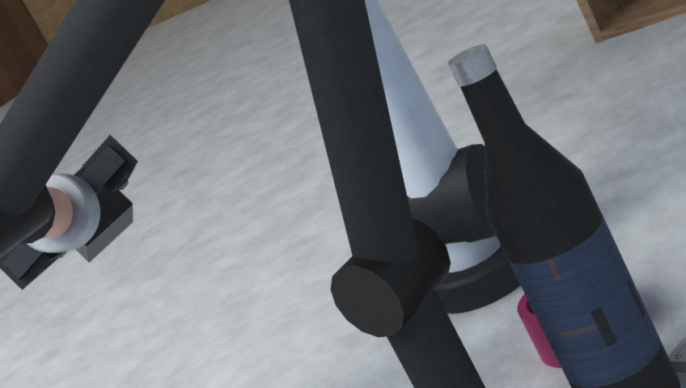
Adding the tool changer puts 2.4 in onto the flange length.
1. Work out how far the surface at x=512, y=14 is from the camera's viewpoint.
90.9 in.
